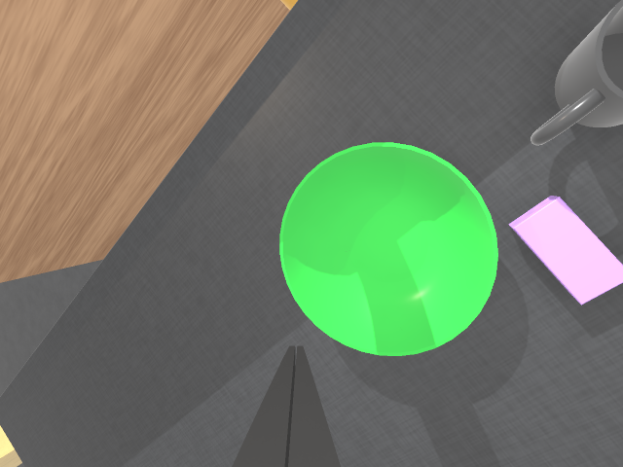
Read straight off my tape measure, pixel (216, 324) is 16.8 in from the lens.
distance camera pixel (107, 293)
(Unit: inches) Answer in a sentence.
The depth of pixel (107, 293) is 19.5 in.

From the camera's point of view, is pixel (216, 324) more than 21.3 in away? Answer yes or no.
No.

